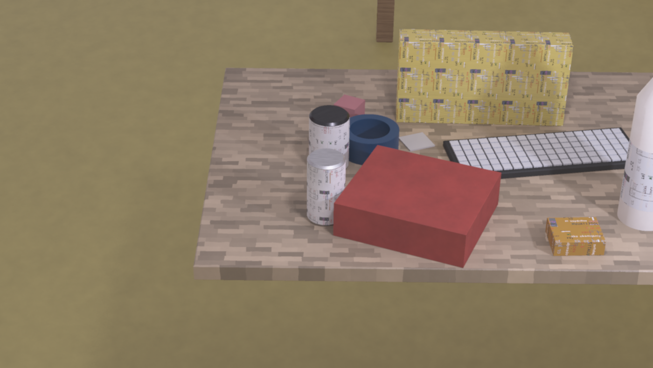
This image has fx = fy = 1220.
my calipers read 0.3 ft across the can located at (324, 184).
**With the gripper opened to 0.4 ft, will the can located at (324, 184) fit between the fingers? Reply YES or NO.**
YES

